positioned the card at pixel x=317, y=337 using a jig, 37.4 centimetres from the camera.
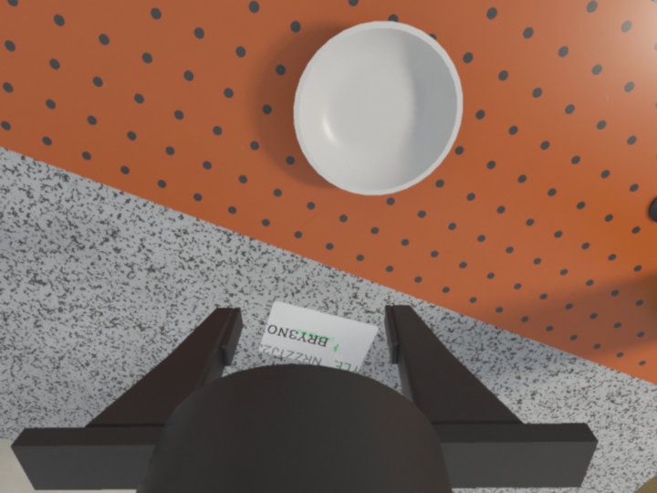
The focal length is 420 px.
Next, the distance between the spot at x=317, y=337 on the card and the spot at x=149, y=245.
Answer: 16.1 centimetres
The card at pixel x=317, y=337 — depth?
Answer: 37.4 centimetres
